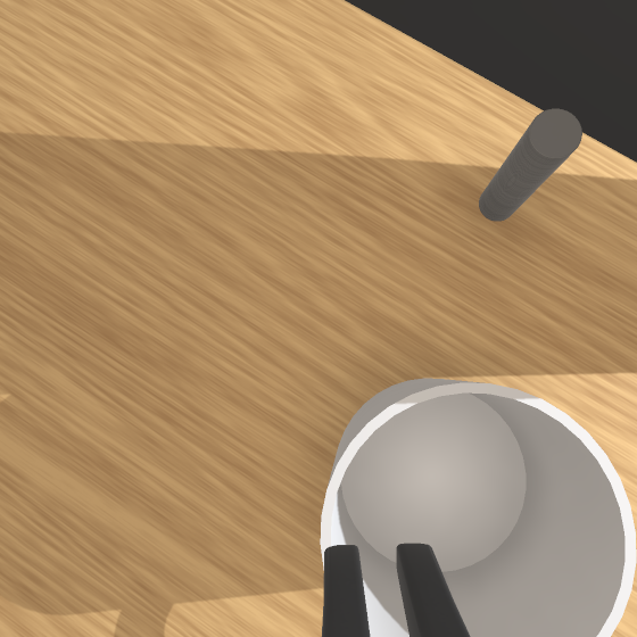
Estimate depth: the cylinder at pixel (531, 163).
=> ~19.4 centimeters.
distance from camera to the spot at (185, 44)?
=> ~28.2 centimeters.
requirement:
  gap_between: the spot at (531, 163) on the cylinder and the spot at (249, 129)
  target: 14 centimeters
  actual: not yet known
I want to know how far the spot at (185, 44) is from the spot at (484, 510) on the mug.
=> ~26.4 centimeters.
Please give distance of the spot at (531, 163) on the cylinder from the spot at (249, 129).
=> ~14.1 centimeters.
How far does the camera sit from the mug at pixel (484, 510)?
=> ~24.8 centimeters.
